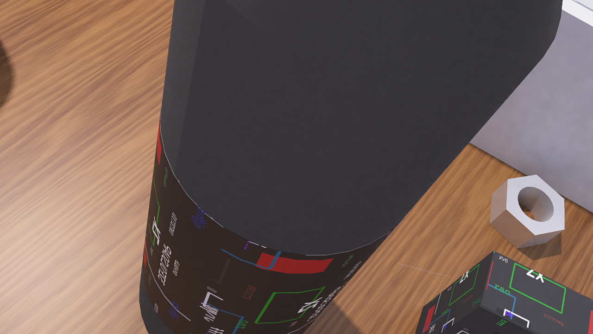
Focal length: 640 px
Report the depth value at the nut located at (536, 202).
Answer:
~40.9 centimetres.
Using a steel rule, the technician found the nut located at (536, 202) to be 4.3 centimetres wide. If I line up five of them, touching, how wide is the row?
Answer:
21.5 centimetres.
